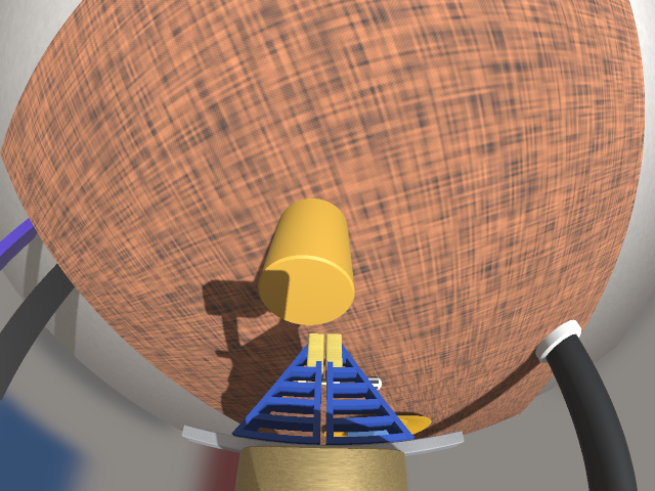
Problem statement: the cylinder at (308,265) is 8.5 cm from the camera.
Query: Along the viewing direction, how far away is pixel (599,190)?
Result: 10.9 cm
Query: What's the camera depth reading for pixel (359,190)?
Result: 12.1 cm
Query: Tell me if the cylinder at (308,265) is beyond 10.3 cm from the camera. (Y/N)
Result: N
